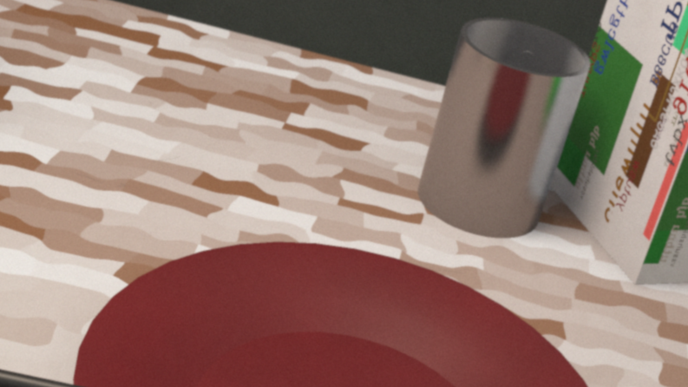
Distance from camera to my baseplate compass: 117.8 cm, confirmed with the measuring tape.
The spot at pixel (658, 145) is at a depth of 61.9 cm.
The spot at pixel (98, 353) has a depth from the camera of 48 cm.
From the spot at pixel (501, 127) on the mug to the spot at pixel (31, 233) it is 22.5 cm.
